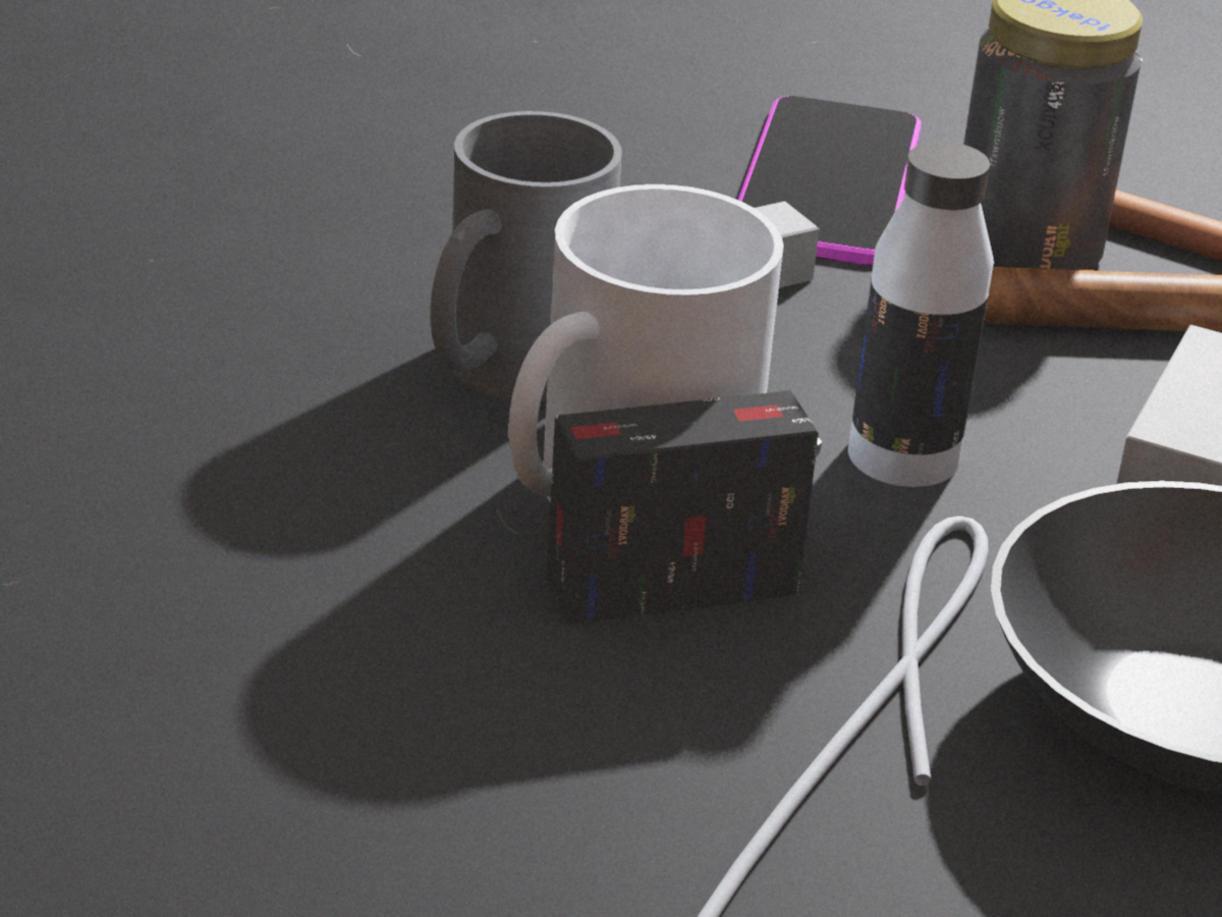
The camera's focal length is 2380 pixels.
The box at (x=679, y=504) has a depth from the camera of 0.826 m.
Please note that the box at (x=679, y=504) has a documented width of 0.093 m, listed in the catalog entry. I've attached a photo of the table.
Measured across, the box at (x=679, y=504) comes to 0.093 m.
